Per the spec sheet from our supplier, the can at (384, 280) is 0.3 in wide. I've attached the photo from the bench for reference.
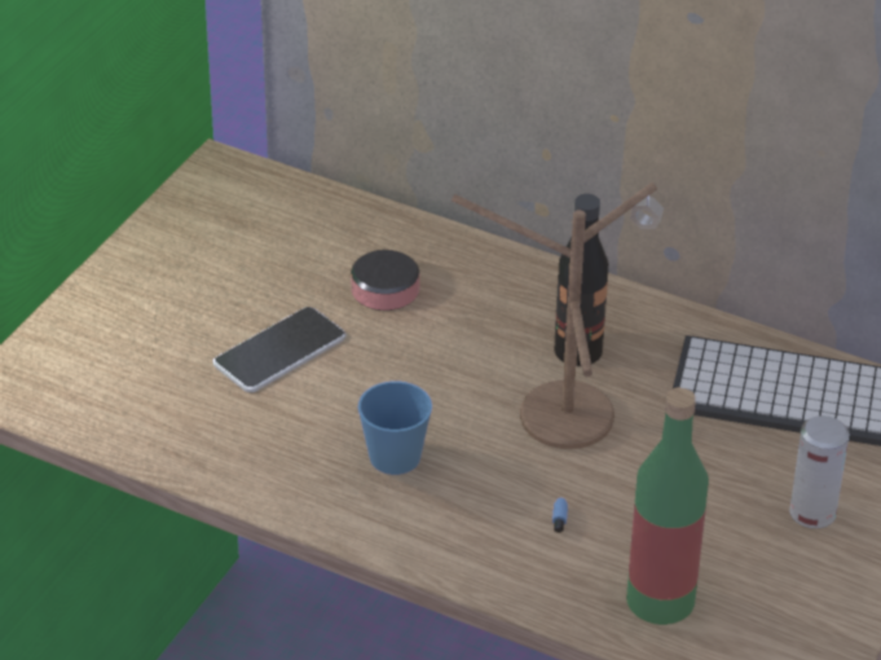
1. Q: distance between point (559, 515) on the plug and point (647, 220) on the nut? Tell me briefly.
Around 1.1 ft, point to point.
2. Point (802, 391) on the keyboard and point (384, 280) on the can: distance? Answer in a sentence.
I'd say 1.7 ft.
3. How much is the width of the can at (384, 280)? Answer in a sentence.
That 0.3 in doesn't fit this picture. I'd estimate 0.3 ft.
